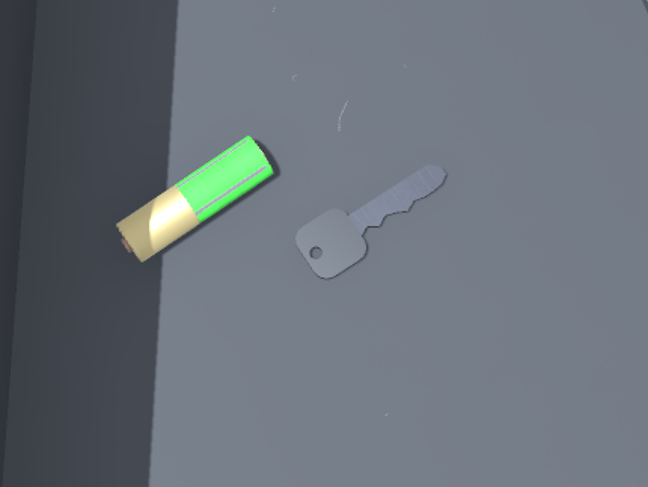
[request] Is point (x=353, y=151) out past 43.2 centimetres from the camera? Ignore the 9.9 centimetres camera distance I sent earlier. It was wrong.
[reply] yes
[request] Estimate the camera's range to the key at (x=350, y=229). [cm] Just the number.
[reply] 67.2
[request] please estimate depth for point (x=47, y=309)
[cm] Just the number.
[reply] 67.2
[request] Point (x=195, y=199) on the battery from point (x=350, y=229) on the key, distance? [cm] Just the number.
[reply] 5
